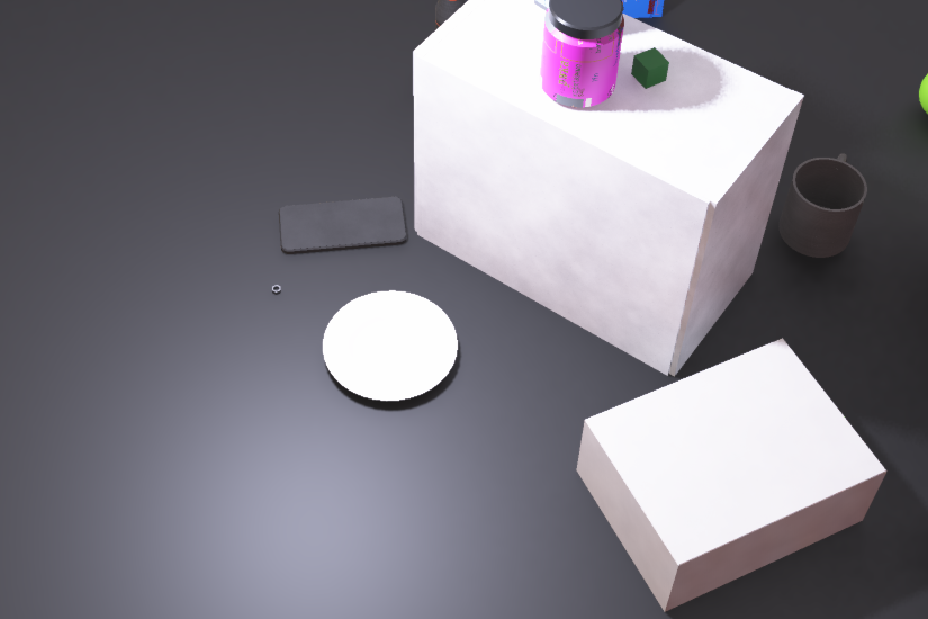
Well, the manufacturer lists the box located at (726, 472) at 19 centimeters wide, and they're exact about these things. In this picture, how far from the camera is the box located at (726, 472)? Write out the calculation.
True size = 19.0 cm (your figure)
Edge pixels: (609, 522), (841, 415)
Size in the image = √((841 − 609)² + (522 − 415)²) = 255 px
Focal length ≈ 1400 px
Depth = focal length × true size ÷ size in the image = 1400 × 19.0 ÷ 255 = 104.3 cm
